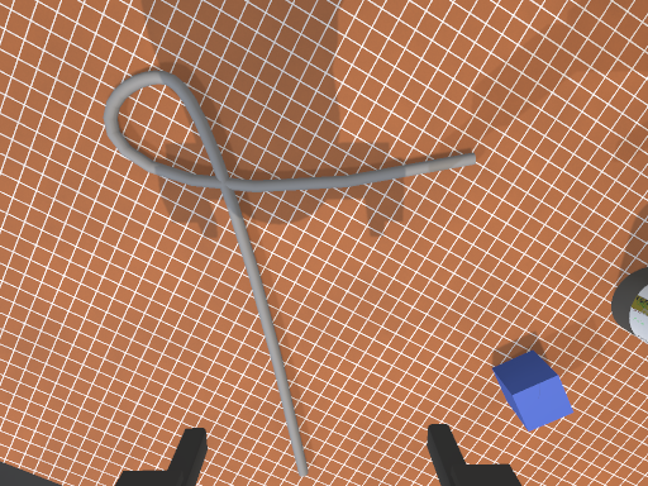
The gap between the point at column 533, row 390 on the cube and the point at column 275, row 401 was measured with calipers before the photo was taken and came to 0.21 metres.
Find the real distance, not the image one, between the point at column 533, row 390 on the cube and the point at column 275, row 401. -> 0.21 metres
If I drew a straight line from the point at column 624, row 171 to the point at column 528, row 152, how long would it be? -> 0.077 metres
